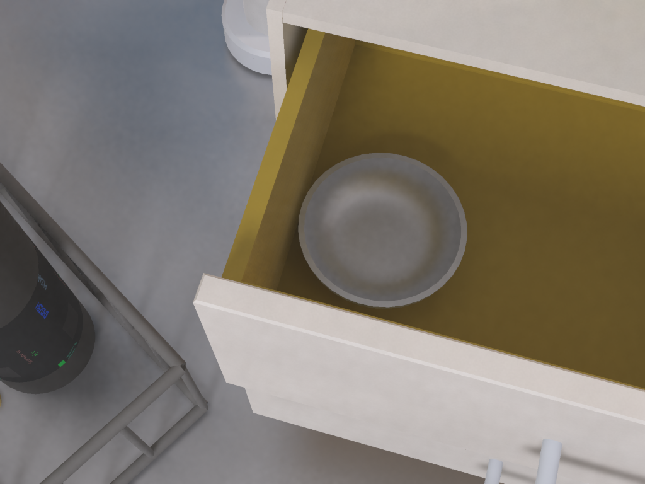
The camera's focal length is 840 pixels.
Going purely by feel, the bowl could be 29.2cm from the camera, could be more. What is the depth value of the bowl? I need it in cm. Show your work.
Physical size ≈ 8.4 cm
Edge pixels: (324, 172), (439, 287)
Size in the image = √((439 - 324)² + (287 - 172)²) = 163 px
Depth = focal length × physical size / size in the image = 840 × 8.4 / 163 = 43.3 cm
